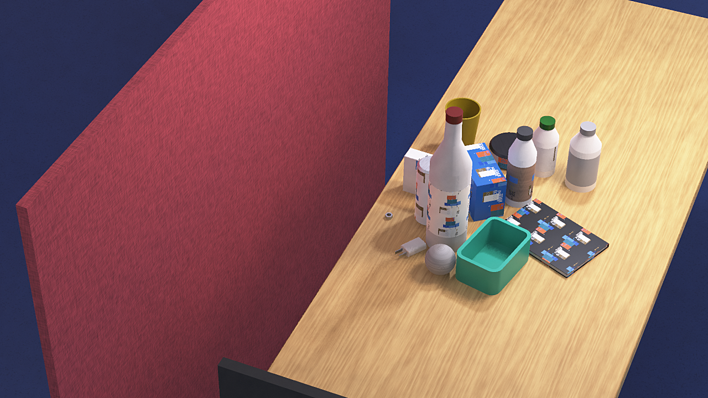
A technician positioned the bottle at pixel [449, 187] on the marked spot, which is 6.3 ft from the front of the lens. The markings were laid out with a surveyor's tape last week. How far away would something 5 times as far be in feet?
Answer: 31.5 ft.
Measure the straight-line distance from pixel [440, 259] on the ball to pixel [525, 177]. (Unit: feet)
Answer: 0.6 ft.
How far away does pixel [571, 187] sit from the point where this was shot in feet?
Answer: 6.9 ft.
